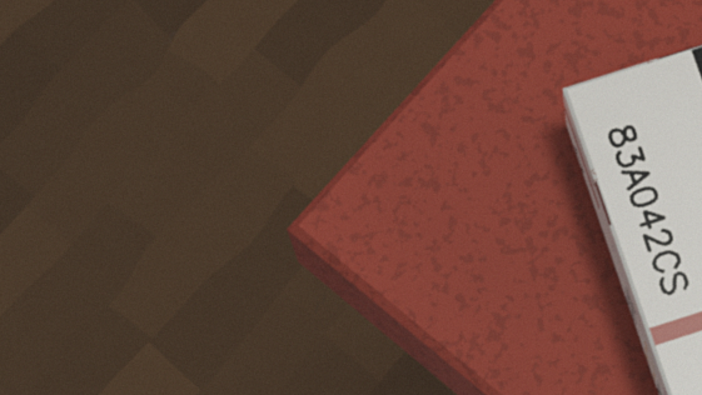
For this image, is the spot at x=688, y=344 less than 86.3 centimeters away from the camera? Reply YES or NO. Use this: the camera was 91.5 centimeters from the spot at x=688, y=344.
NO.

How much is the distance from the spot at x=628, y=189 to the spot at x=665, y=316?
3.2 centimeters

